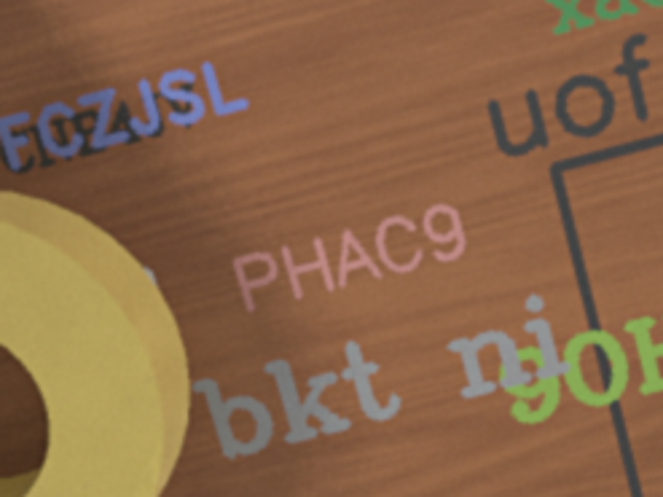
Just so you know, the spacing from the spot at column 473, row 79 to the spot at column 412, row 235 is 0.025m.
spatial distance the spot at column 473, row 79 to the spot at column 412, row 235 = 0.025m
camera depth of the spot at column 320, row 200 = 0.178m
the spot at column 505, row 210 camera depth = 0.176m
